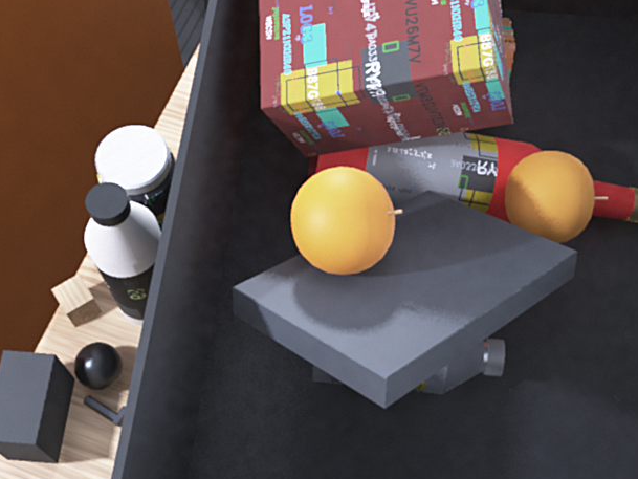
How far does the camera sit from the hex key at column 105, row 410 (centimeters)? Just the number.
76.1

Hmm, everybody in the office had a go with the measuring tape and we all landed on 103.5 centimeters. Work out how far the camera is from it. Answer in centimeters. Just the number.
103.5

